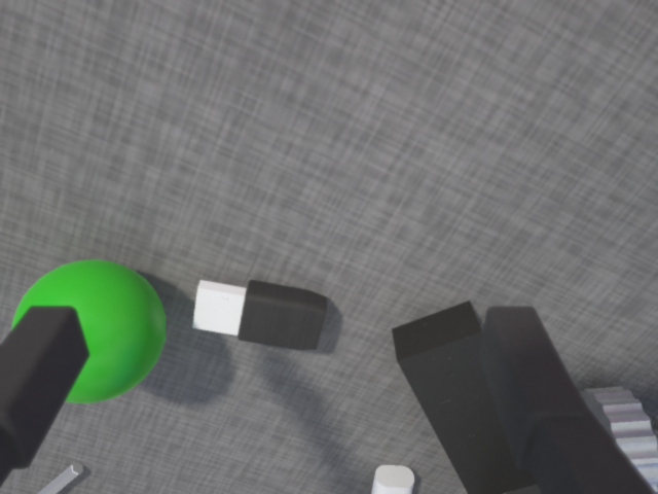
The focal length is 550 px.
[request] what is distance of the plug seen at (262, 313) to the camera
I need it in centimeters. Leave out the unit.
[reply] 18
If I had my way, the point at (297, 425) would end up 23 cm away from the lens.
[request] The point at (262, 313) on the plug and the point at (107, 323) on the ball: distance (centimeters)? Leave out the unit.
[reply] 5
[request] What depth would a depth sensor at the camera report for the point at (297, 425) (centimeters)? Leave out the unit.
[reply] 22
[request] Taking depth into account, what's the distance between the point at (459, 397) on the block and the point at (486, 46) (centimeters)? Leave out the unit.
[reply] 11
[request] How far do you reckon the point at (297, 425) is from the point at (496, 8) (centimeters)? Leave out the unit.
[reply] 16
